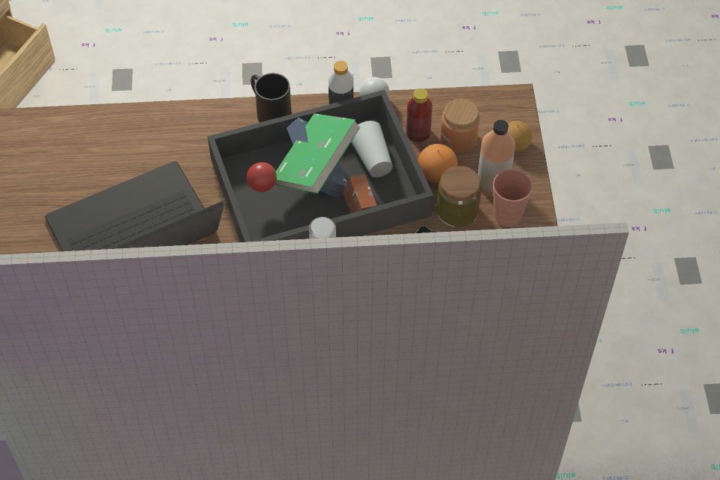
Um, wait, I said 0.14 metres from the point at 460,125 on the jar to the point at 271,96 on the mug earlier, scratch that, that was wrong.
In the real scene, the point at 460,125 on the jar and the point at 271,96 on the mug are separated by 0.44 metres, point to point.
